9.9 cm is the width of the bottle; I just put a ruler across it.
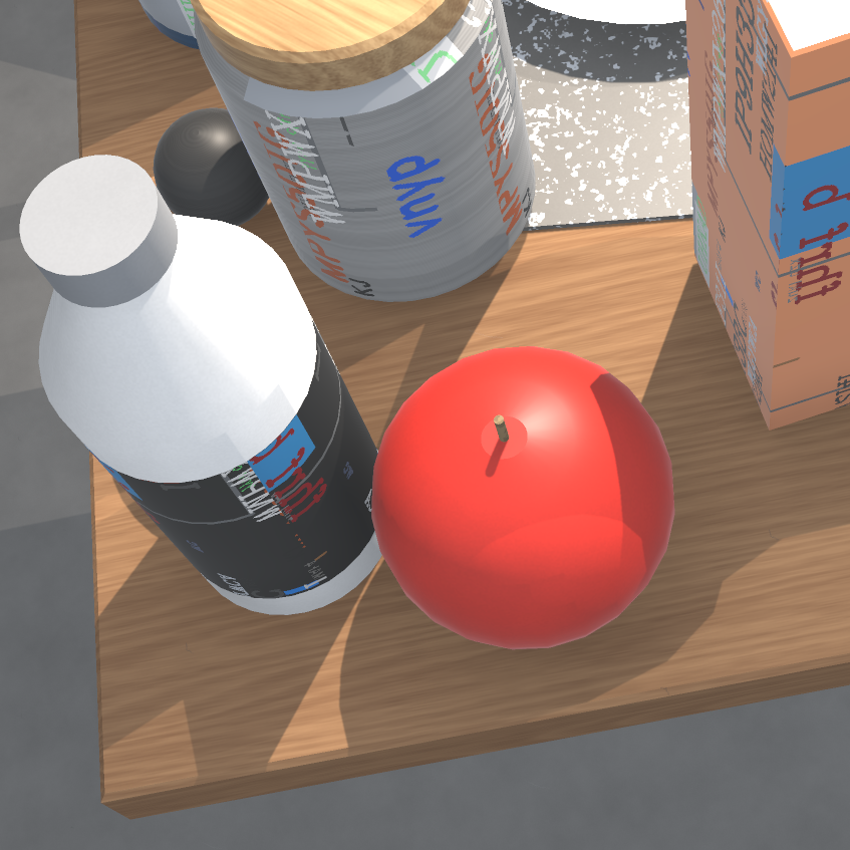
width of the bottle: 9.9 cm
